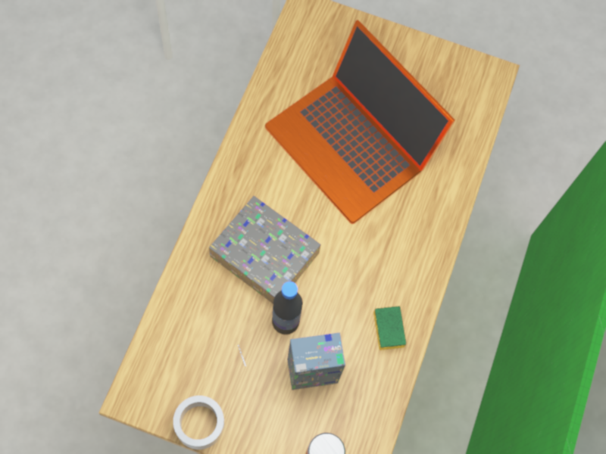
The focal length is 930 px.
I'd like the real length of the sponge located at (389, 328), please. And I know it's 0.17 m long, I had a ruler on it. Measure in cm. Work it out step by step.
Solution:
Physical size = 17.0 cm (given)
There's nothing to calculate: the length is 17.0 cm.
